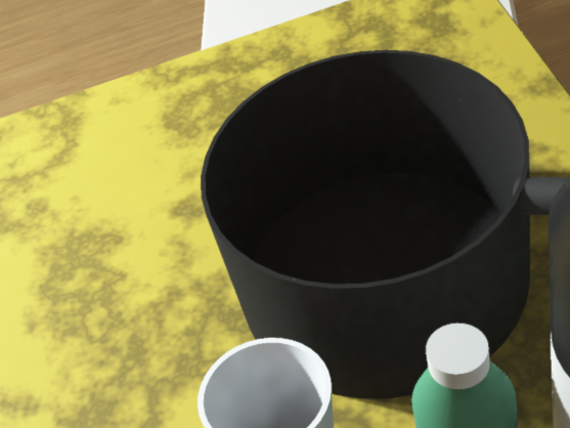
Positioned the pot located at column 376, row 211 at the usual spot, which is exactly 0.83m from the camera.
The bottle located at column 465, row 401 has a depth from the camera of 0.574m.
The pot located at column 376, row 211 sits 0.83m from the camera.
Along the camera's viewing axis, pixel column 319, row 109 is 0.804m out.
